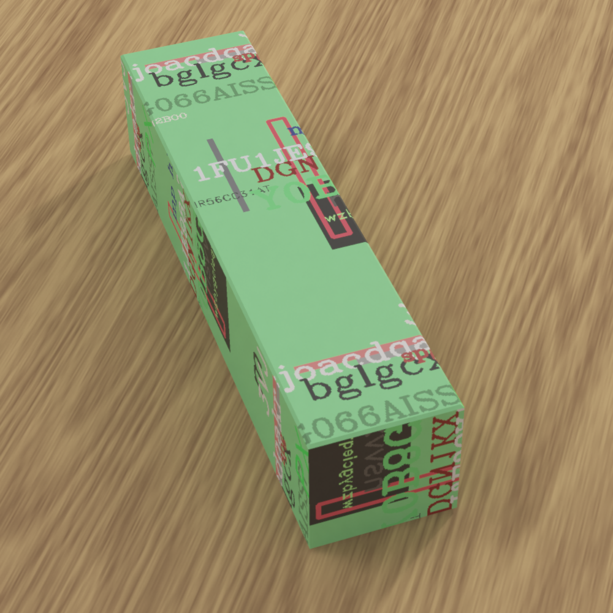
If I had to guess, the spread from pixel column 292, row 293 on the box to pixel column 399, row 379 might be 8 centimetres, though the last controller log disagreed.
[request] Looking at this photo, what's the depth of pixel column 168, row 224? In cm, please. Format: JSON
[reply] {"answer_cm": 51.7}
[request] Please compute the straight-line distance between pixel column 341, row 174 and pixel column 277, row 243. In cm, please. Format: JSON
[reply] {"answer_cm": 9.2}
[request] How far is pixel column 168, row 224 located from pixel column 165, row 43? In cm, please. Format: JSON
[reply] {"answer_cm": 11.2}
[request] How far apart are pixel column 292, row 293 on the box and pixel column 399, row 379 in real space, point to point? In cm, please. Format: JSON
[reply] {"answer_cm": 4.2}
